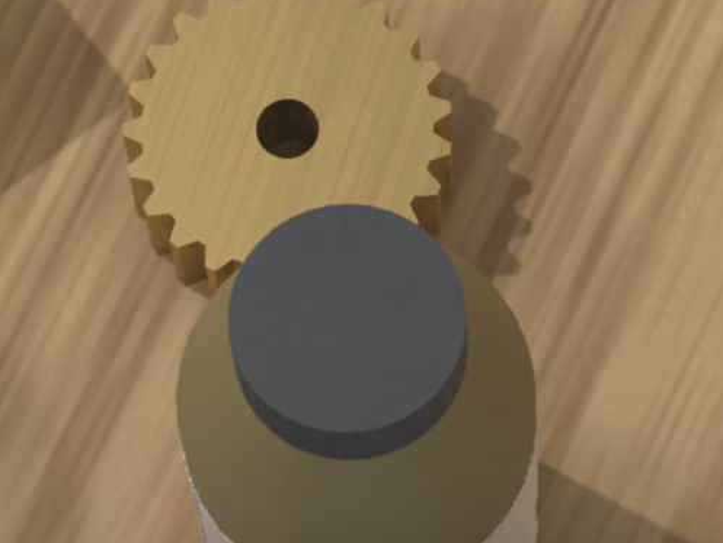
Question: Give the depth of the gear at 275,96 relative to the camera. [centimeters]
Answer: 83.1 cm.

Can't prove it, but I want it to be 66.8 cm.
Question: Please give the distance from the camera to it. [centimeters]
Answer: 83.1 cm.

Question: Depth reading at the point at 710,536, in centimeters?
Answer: 82.9 cm.

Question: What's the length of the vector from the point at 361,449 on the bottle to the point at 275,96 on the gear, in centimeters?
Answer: 12.1 cm.

